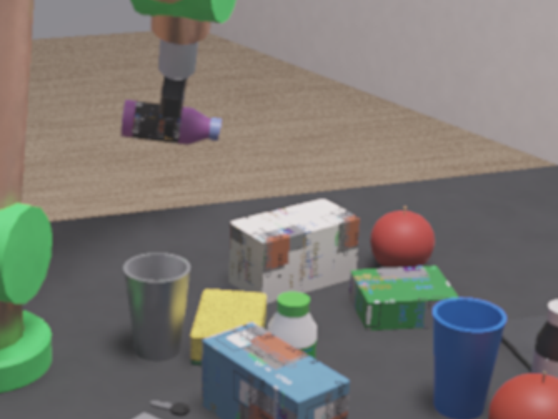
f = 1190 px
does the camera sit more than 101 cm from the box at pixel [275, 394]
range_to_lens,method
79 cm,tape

no

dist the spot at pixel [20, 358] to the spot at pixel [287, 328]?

20 cm

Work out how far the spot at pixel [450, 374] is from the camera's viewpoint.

85 cm

